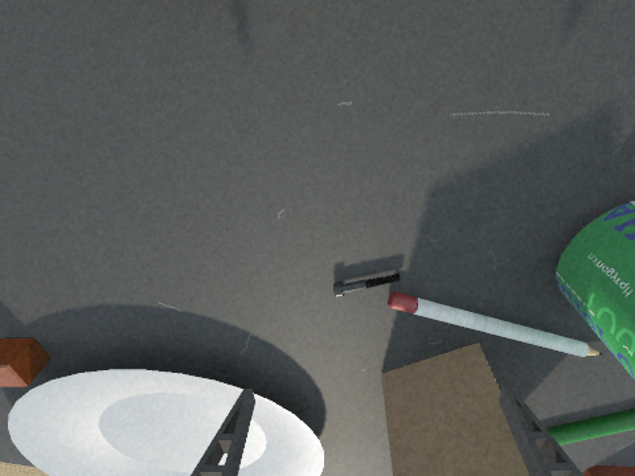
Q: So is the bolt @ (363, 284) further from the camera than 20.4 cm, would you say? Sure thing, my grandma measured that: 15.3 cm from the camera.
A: nope
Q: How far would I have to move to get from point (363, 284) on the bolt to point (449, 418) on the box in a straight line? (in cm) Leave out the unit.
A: 8.2
